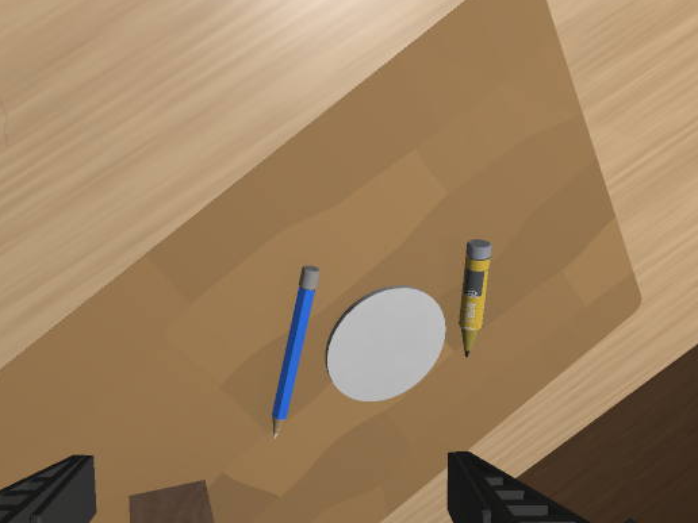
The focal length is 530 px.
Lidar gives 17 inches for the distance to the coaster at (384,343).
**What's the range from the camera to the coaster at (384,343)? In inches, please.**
17 inches.

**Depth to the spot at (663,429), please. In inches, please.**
115.2 inches.

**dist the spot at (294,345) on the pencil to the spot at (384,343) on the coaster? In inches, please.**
3.3 inches.

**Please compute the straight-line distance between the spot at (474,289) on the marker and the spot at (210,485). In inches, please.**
10.6 inches.

